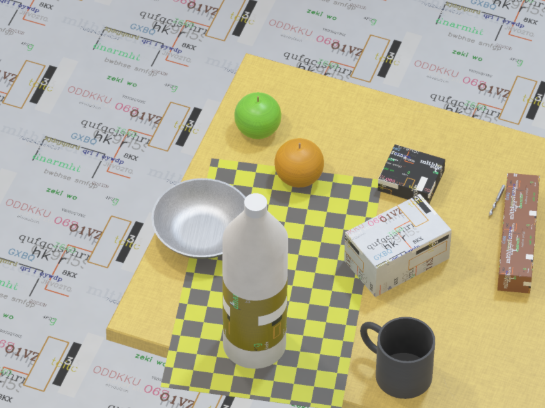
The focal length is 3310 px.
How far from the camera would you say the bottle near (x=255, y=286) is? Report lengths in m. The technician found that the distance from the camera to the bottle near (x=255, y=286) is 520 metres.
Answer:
About 4.43 metres, going by the photo. Is 520 metres a typo?
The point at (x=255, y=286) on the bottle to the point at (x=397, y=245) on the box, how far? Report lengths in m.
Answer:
0.29 metres
